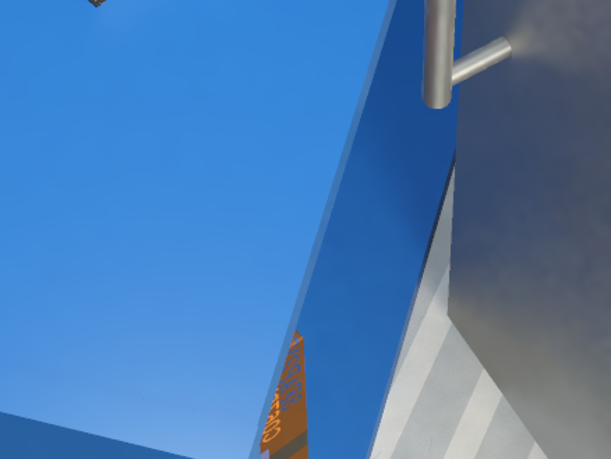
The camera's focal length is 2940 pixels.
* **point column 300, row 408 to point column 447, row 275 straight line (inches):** 7.8
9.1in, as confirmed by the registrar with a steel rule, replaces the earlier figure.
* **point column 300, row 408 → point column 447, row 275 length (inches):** 9.1
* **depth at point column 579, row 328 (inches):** 53.7
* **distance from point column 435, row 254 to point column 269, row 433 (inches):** 9.8
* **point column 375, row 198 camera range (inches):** 61.8
